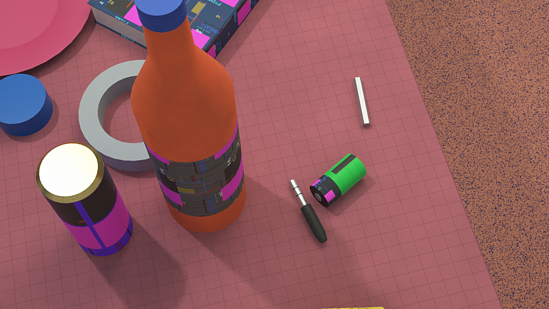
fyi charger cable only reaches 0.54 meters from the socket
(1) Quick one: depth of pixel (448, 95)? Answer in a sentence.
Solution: It's roughly 1.858 meters from the lens.
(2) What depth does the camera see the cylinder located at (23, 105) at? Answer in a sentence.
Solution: The depth is 0.74 meters.
